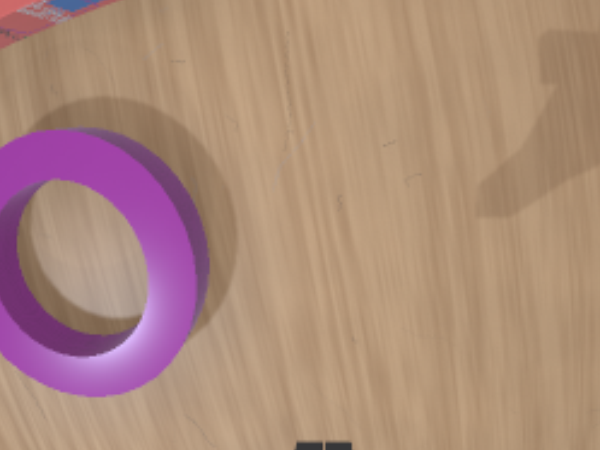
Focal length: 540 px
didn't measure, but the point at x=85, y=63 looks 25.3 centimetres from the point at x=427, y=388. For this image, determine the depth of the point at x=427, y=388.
roughly 23.7 centimetres

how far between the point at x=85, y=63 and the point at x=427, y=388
roughly 21 centimetres

